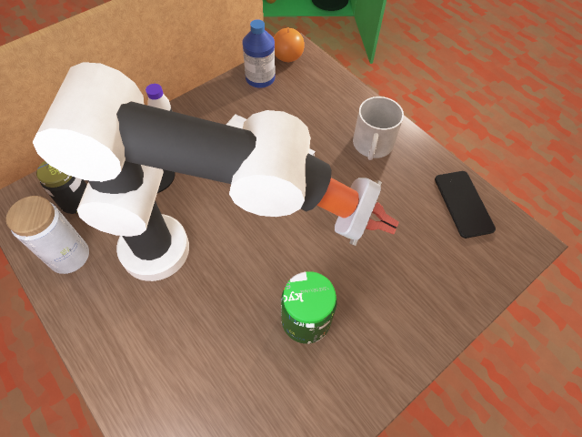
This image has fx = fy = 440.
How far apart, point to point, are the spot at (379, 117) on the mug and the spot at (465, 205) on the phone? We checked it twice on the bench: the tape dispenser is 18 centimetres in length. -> ~26 centimetres.
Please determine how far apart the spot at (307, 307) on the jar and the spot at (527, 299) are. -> ~124 centimetres.
